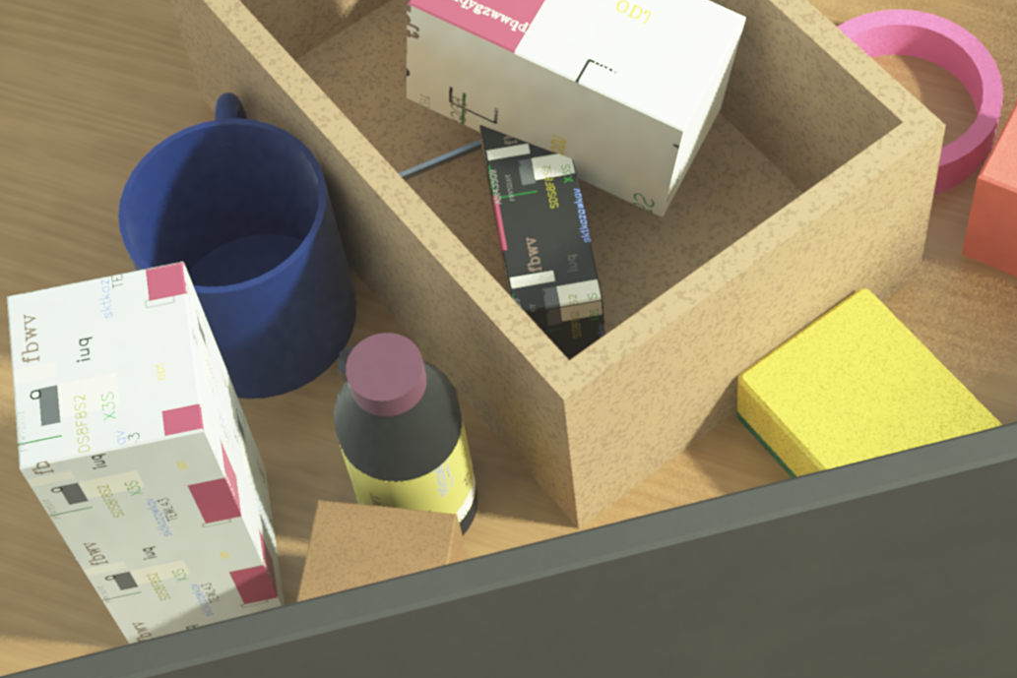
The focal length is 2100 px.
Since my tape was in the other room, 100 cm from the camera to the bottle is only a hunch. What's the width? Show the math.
Distance from the camera: about 84.1 cm
Opposite edges: (341, 451), (463, 426)
Apparent size = sqrt((463 - 341)^2 + (451 - 426)^2) = 125 px
Real size = distance from the camera * apparent size / focal length = 84.1 * 125 / 2100 = 5.0 cm
